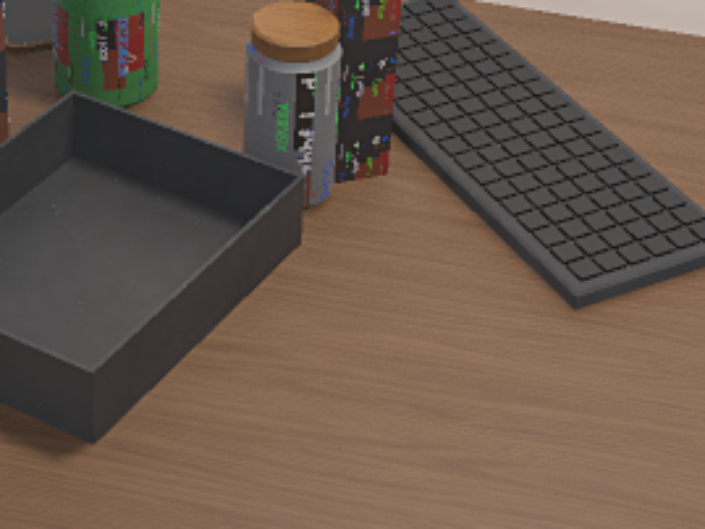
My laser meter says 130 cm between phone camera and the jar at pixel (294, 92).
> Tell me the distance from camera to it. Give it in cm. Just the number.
130
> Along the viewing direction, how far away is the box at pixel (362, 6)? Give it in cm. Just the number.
131.2
